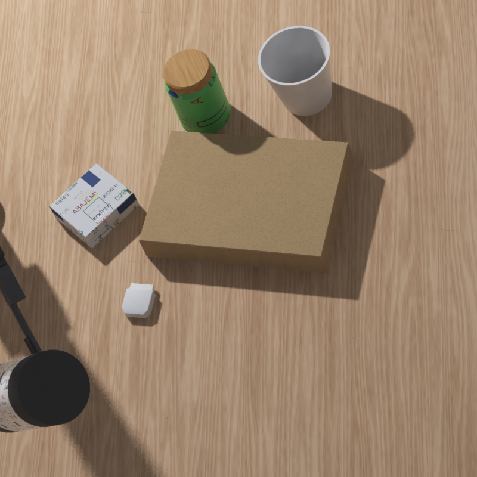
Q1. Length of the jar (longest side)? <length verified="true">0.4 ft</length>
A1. 0.4 ft

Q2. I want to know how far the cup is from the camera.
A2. 8.4 ft

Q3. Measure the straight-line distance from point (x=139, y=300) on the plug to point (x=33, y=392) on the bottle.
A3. 1.4 ft

